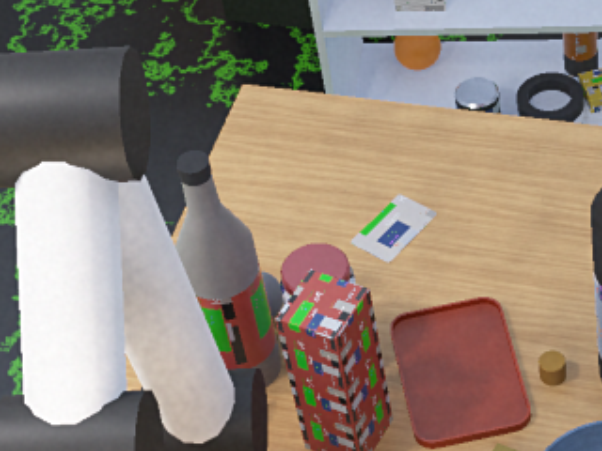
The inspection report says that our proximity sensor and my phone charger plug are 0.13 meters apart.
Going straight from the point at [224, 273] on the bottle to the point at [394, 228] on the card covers 0.31 meters.
